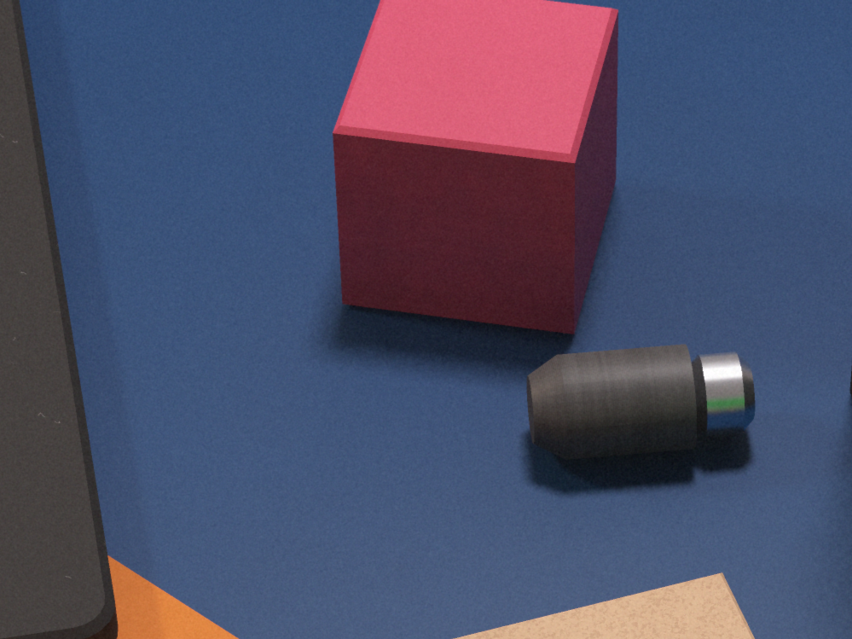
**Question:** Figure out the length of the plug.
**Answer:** Roughly 5.1 centimeters.

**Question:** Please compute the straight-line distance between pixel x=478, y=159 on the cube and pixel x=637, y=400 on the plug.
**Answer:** Roughly 6.6 centimeters.

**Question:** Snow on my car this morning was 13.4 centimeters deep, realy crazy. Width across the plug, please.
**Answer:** Roughly 2.3 centimeters.

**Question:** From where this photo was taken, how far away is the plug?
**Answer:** Roughly 81 centimeters.

